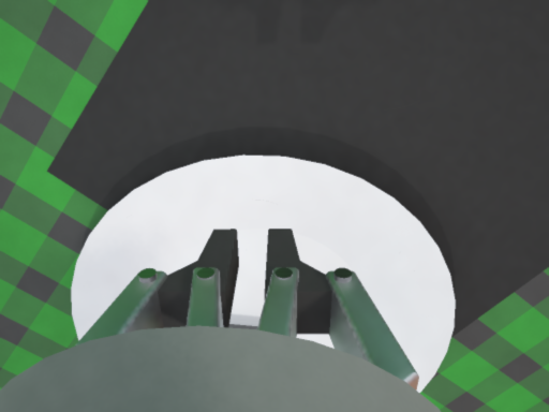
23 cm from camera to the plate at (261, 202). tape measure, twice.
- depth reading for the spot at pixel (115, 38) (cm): 20.5
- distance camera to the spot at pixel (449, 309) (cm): 25.1
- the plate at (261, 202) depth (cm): 23
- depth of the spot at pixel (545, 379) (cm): 30.3
